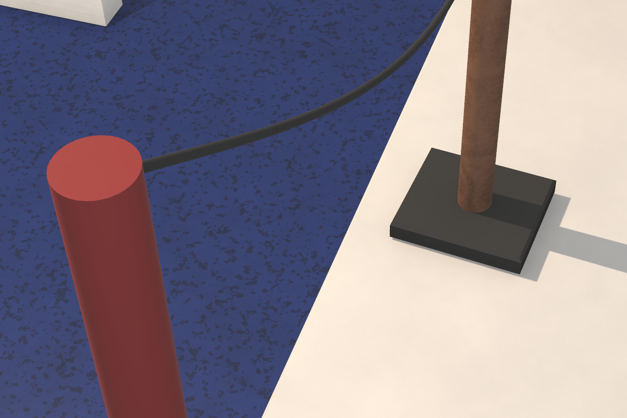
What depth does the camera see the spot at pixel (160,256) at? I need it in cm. 174.1 cm
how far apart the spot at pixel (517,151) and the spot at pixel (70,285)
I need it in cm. 94.6 cm
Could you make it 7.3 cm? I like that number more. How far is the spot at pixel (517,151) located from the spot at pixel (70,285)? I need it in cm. 94.6 cm
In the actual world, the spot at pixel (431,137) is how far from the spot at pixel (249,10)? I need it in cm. 126.1 cm
